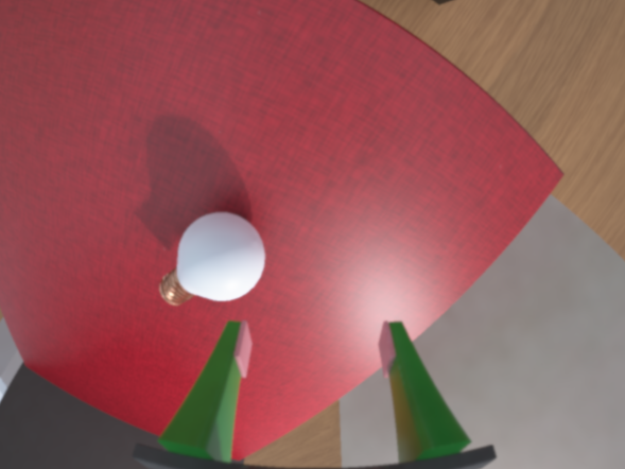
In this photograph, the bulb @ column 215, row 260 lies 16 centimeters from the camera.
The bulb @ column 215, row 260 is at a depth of 16 centimeters.
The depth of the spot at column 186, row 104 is 16 centimeters.
